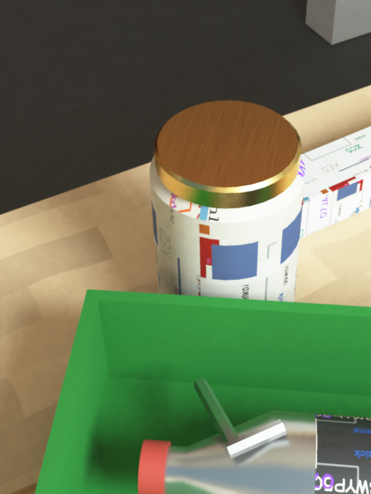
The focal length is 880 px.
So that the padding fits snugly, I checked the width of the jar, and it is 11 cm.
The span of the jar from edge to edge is 11 cm.
